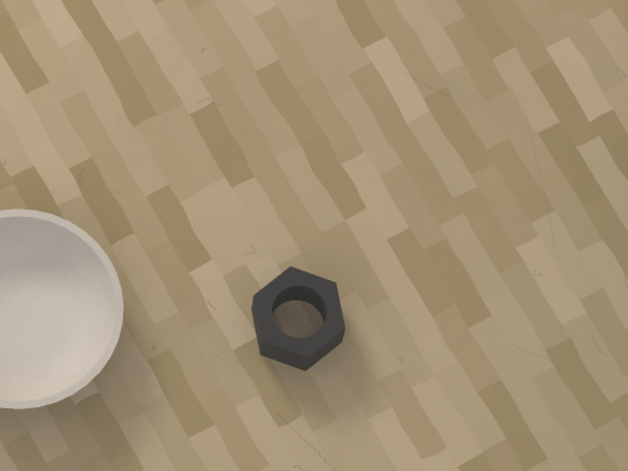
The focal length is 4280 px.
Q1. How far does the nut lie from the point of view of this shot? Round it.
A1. Around 163 centimetres.

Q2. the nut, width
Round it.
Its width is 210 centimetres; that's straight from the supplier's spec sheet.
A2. That 210 centimetres doesn't fit this picture. I'd estimate 4 centimetres.

